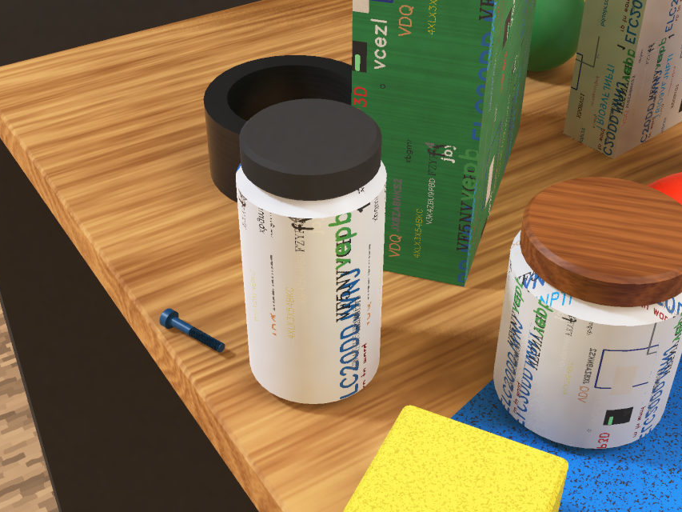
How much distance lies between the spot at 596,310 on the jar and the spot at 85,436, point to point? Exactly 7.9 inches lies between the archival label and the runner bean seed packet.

31.1 inches.

